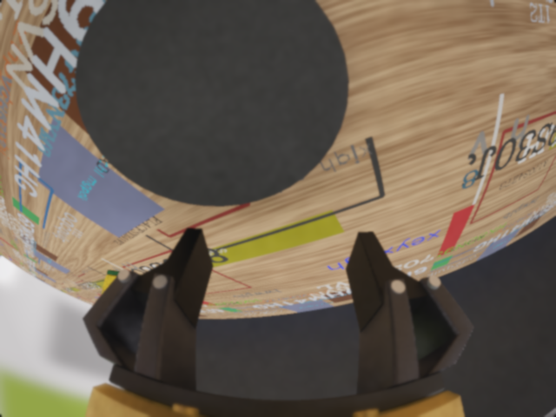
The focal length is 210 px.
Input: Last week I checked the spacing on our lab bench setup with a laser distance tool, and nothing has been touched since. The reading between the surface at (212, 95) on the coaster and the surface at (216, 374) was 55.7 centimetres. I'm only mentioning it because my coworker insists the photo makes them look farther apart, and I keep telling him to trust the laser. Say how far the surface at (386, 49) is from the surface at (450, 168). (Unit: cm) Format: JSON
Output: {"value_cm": 5.6}
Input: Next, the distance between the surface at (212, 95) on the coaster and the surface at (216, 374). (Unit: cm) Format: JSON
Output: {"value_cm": 55.7}
